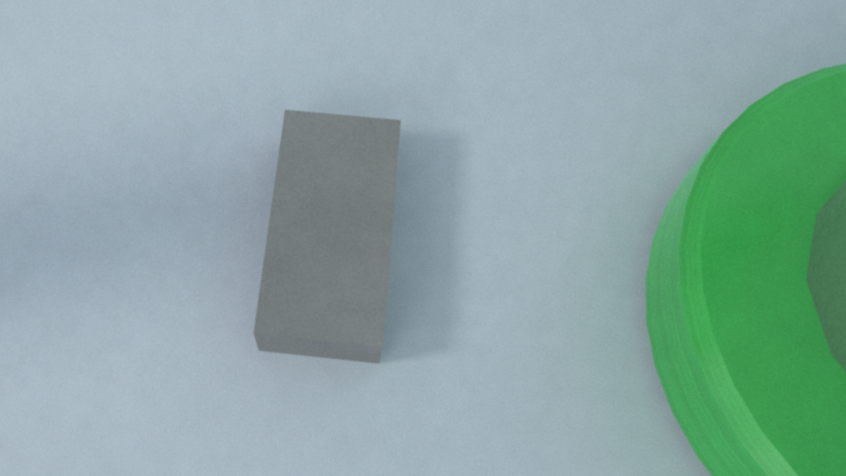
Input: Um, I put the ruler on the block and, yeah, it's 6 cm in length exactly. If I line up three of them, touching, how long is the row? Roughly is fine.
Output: 18 cm.
